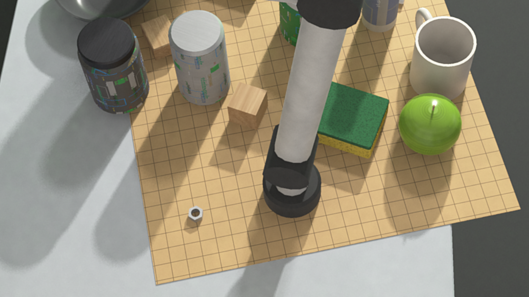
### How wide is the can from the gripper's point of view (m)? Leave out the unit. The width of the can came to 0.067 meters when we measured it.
0.067

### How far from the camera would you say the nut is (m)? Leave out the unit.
1.261

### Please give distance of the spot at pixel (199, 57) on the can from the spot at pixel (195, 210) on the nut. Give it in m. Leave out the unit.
0.193

